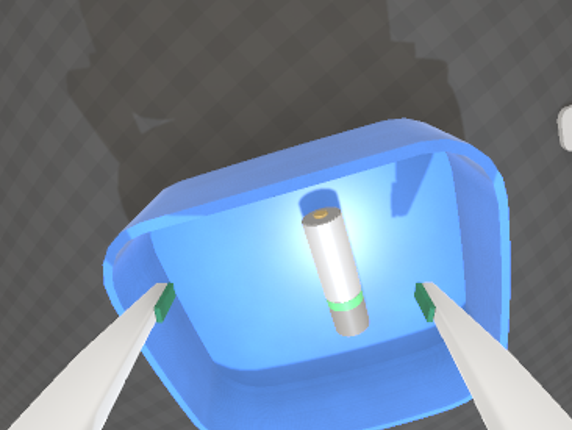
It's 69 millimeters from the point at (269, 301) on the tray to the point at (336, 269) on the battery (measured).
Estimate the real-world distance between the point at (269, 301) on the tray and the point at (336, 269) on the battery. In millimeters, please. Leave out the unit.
69
